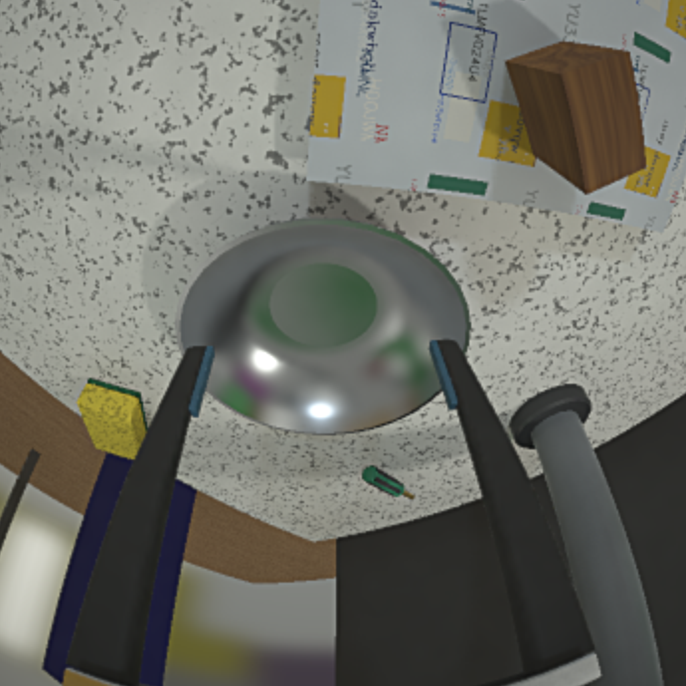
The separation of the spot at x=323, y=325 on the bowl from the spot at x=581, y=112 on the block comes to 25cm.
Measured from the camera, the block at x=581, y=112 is 12.8cm away.
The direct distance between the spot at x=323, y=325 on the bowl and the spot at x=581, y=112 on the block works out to 25cm.
